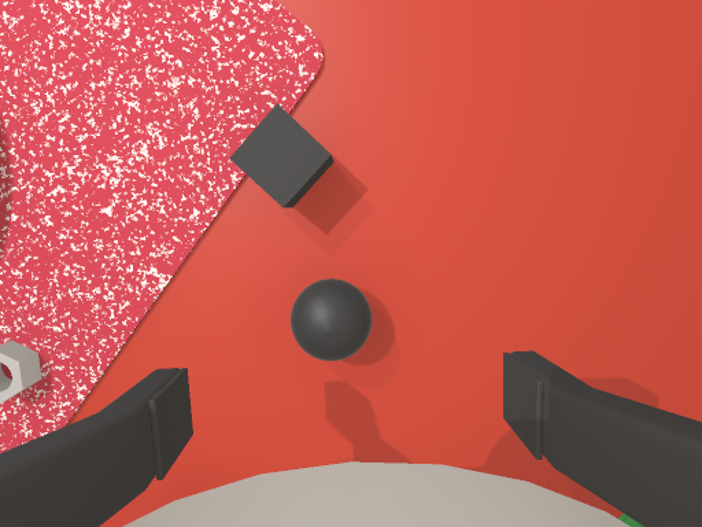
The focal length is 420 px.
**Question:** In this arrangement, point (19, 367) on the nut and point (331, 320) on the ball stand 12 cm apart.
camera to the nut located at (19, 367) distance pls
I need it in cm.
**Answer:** 15.6 cm.

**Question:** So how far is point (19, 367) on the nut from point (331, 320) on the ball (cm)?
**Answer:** 12 cm.

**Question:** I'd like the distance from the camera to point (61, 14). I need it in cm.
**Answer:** 14.9 cm.

